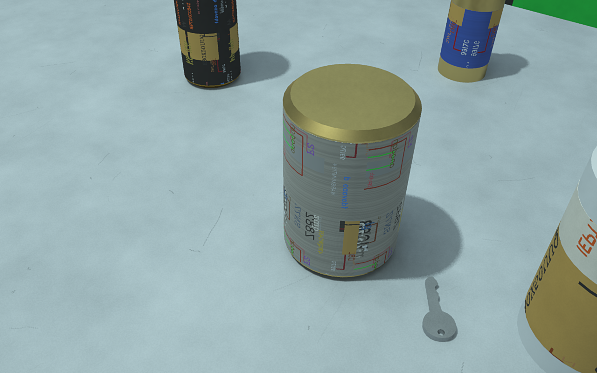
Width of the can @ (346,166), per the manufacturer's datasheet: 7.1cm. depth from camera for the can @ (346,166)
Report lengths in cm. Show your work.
Real span = 7.1 cm (given)
Edges: (283, 170), (410, 170)
Span in pixels = 410 - 283 = 127 px
Focal length ≈ 540 px
Depth = focal length · real span / span in pixels = 540 · 7.1 / 127 = 30.2 cm
